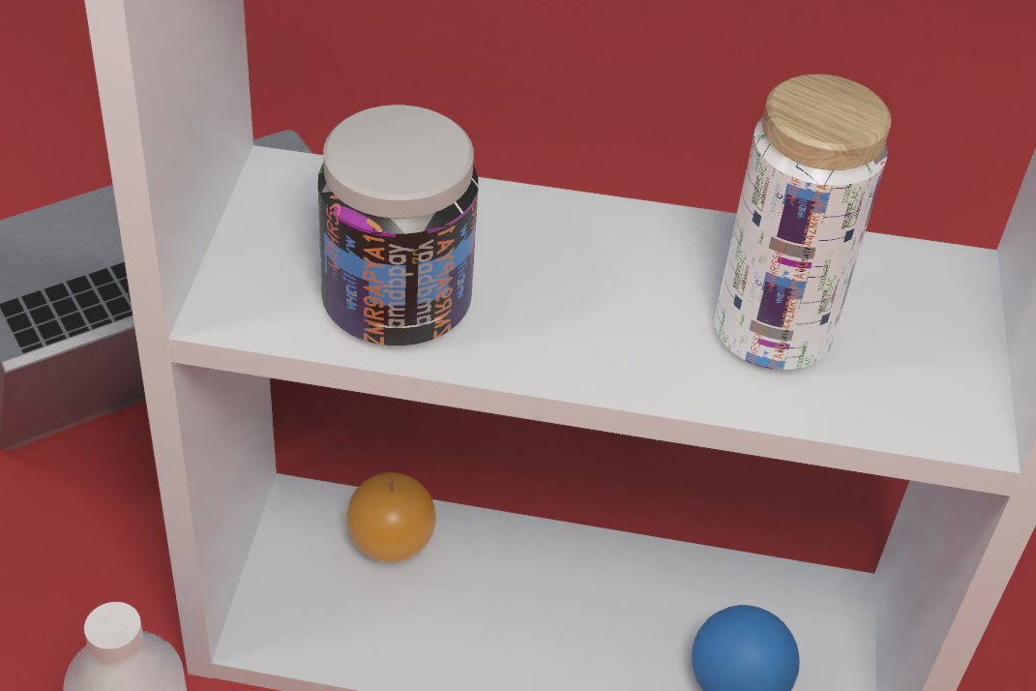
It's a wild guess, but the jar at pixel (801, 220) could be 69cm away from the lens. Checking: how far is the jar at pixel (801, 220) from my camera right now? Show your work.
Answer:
True size ≈ 15.1 cm
Opposite edges: (757, 365), (840, 76)
Size in pixels = sqrt((840 - 757)^2 + (365 - 76)^2) = 301 px
Focal length ≈ 1560 px
Depth = focal length * true size / size in pixels = 1560 * 15.1 / 301 = 78.3 cm
